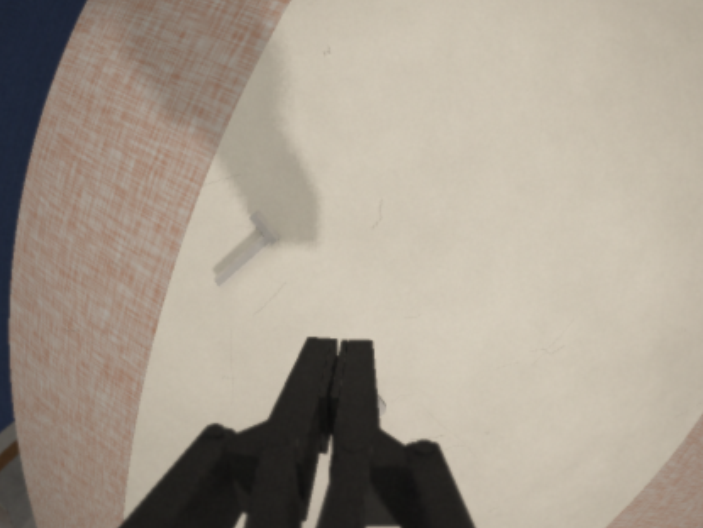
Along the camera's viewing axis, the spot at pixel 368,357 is 4.8 inches out.
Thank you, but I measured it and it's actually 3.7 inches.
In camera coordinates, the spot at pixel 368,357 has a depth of 3.7 inches.
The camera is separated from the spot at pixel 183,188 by 5.3 inches.
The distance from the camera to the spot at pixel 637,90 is 4.4 inches.
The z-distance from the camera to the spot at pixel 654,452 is 6.3 inches.
